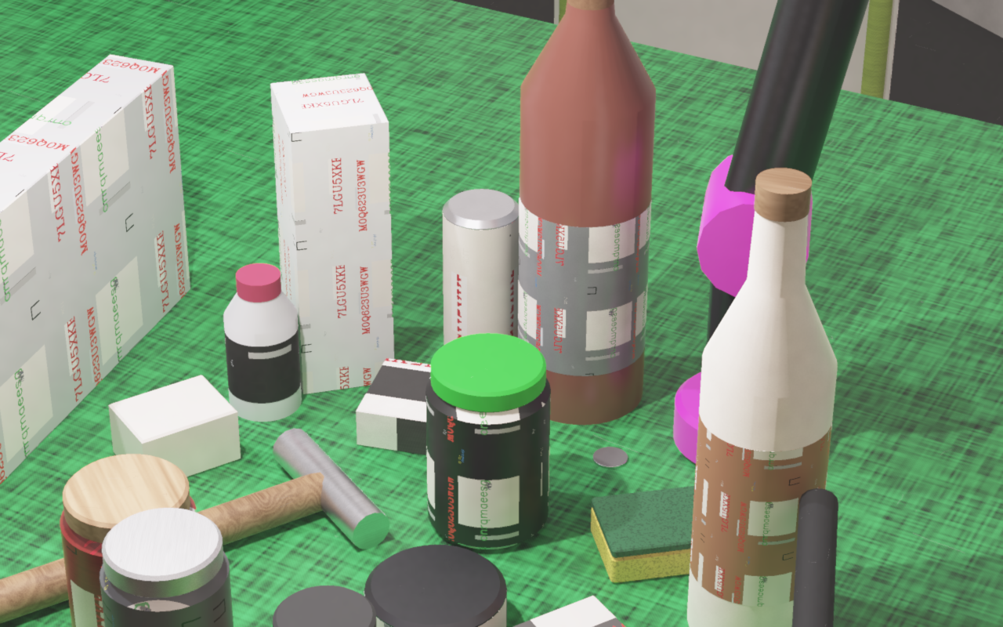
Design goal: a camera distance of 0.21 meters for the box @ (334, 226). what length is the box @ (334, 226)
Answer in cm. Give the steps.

Distance ≈ 157.7 cm
Edges: (328, 78), (344, 388)
Size in pixels = √((344 - 328)² + (388 - 78)²) = 310 px
Focal length ≈ 2290 px
Physical size = distance × size in pixels / focal length = 157.7 × 310 / 2290 = 21.3 cm
